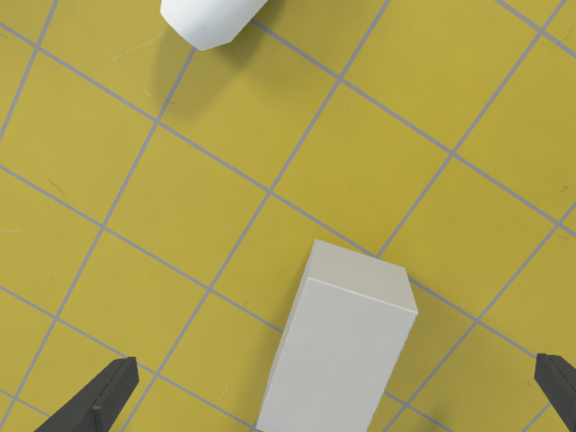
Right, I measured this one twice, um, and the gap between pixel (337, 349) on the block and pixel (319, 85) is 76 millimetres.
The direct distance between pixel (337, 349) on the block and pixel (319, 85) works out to 76 millimetres.
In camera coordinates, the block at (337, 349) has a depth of 129 millimetres.
